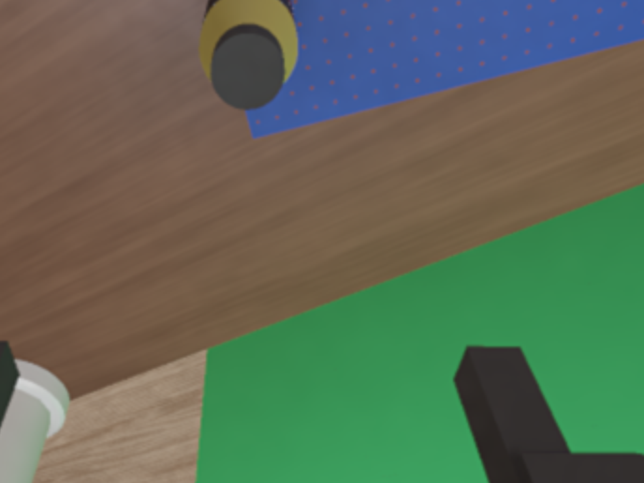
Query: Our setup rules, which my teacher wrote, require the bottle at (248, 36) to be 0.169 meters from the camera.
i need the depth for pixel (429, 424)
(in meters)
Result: 0.687 meters.
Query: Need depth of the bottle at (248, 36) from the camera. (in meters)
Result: 0.233 meters.
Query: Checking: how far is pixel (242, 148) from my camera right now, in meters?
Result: 0.358 meters.
